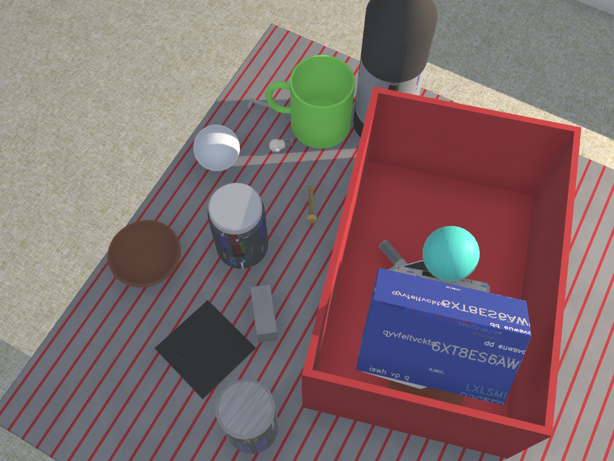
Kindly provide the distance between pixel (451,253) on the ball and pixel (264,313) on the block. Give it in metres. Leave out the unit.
0.253
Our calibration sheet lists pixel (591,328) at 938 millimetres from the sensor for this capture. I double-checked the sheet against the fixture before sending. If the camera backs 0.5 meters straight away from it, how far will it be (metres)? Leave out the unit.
1.438
